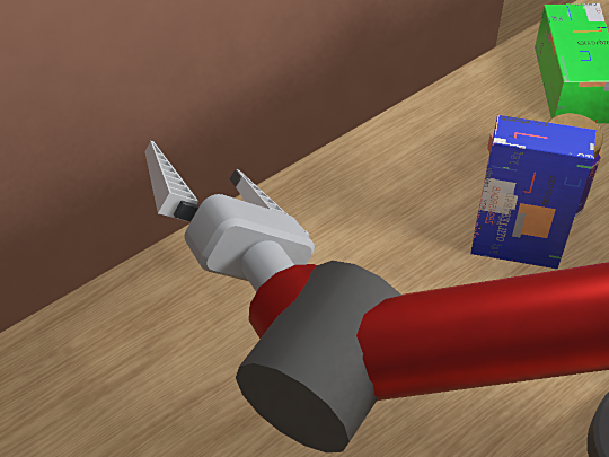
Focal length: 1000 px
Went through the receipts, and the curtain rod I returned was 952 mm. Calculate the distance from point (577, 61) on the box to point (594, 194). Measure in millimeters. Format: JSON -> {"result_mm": 154}
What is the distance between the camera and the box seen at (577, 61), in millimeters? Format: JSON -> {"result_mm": 1122}
